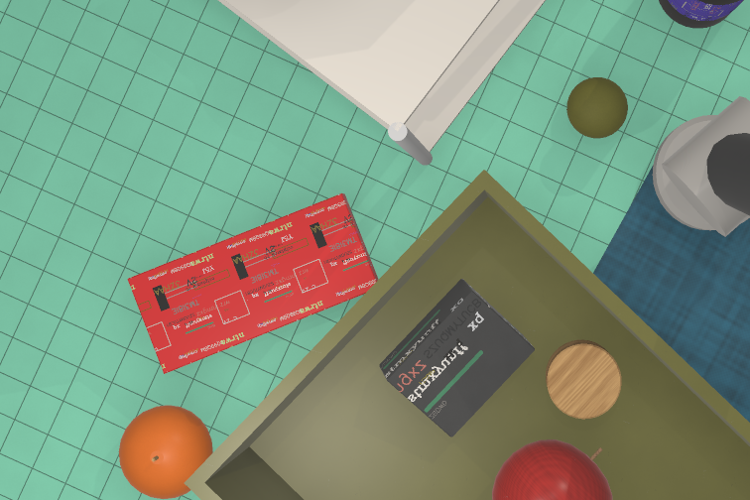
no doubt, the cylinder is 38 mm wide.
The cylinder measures 38 mm across.
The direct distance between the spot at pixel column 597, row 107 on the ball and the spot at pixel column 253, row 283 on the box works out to 193 mm.
